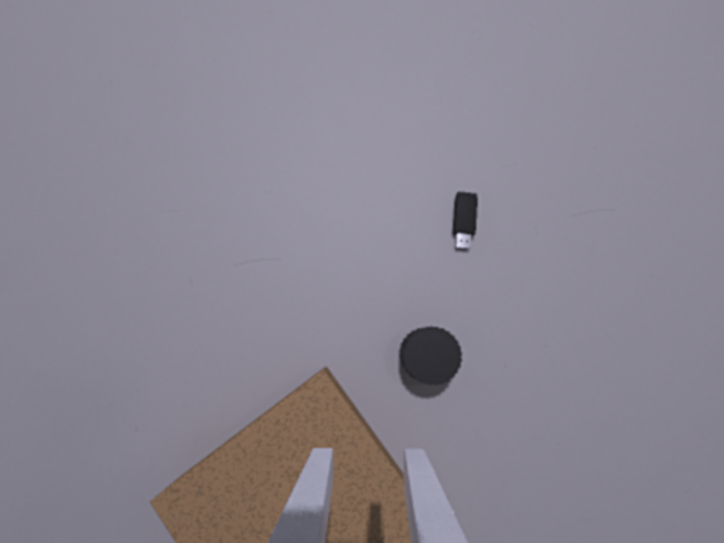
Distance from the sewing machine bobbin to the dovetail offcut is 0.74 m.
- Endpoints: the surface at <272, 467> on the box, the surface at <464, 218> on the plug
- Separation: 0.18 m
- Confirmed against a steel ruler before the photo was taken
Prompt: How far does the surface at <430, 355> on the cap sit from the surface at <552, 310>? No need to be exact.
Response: 0.09 m

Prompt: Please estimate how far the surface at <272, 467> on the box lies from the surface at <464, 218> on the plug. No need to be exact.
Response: 0.18 m

